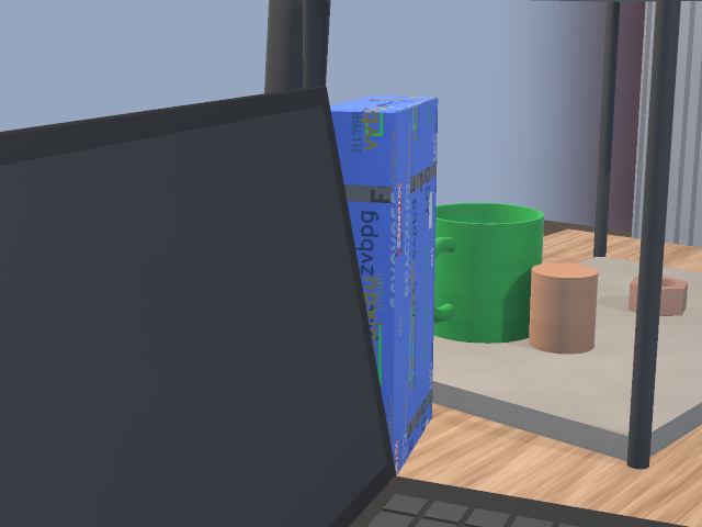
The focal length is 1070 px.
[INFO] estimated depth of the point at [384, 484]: 50.1 centimeters.
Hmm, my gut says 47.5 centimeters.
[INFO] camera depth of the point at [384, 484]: 50.1 centimeters.
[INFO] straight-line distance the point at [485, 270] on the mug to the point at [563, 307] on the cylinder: 5.6 centimeters.
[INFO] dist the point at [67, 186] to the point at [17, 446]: 7.7 centimeters.
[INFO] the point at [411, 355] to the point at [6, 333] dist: 29.9 centimeters.
